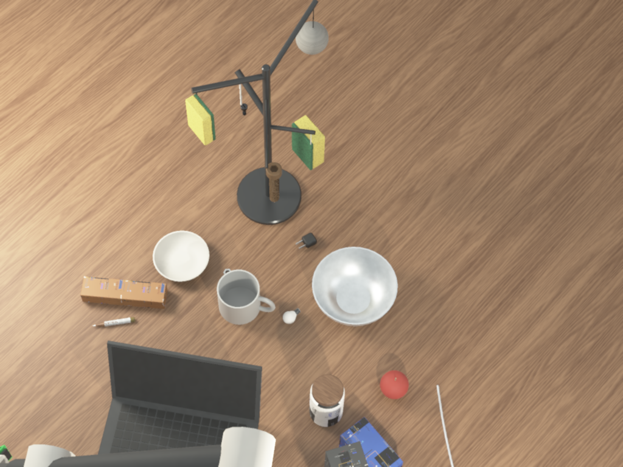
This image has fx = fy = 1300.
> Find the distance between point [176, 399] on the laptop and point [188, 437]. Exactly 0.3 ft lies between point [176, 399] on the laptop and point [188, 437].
0.3 ft.
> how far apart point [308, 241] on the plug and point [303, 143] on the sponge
Approximately 0.9 ft.
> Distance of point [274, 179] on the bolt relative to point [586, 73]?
Approximately 3.5 ft.
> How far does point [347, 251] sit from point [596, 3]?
Approximately 3.5 ft.
